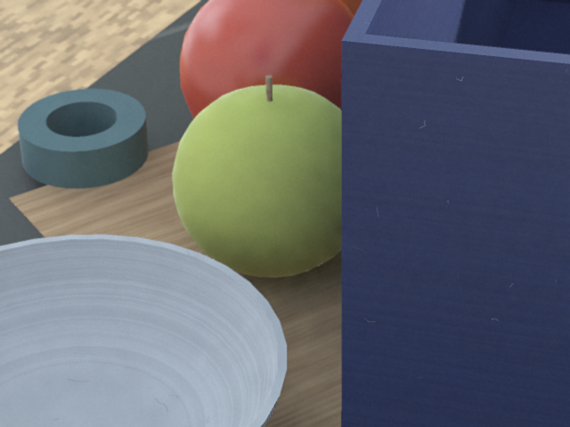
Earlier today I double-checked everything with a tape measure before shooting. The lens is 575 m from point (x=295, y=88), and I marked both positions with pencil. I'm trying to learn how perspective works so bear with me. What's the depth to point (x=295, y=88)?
About 575 mm, going by the photo. Is 575 m a typo?
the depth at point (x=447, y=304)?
Somewhere near 424 mm.
